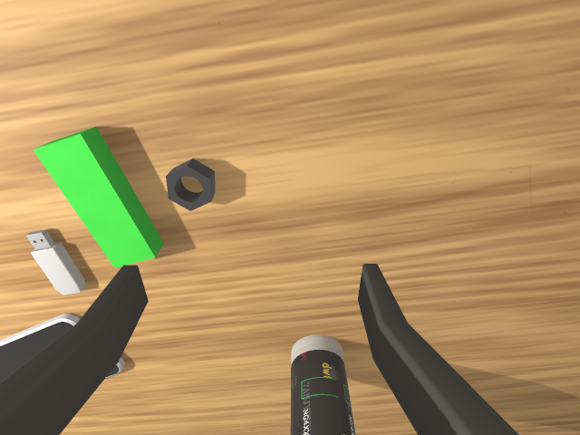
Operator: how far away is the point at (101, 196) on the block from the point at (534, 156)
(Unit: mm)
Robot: Around 260 millimetres
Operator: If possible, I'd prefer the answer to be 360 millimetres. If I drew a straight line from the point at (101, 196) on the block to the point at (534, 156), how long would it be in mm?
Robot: Around 260 millimetres
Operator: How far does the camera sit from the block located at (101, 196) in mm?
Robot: Around 197 millimetres
